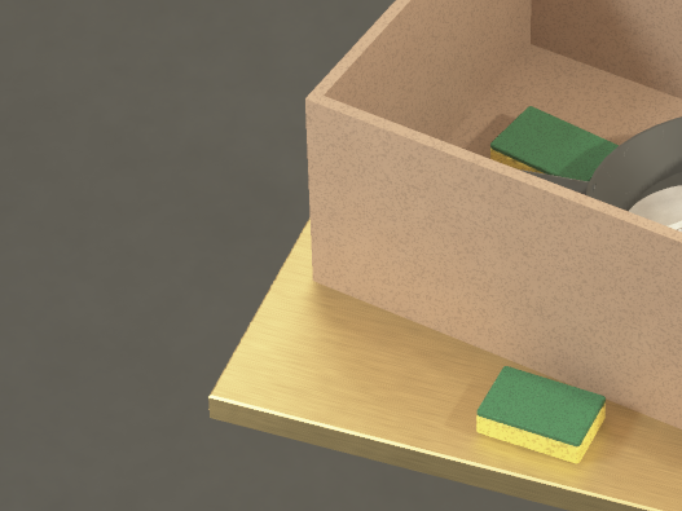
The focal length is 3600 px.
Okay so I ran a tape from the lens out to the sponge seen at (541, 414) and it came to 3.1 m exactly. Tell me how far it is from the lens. Using the given value, 3.1 m.
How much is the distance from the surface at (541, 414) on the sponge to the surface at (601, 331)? I get 0.09 m.
